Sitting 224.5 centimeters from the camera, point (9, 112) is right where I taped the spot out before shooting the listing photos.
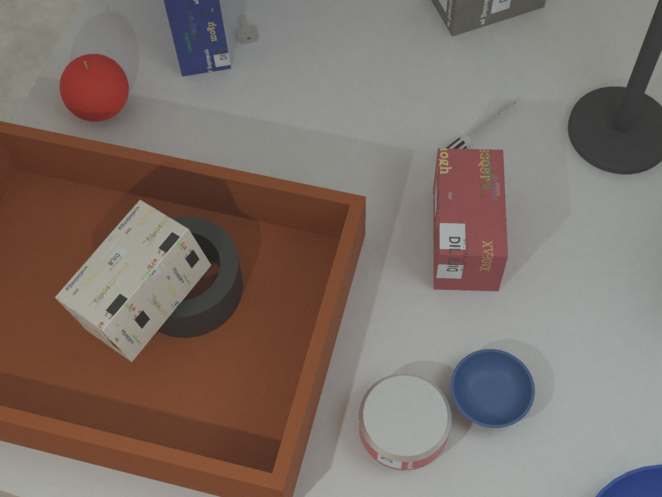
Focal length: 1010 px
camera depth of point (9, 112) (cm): 224.5
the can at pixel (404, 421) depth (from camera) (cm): 103.4
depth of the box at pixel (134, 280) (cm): 100.2
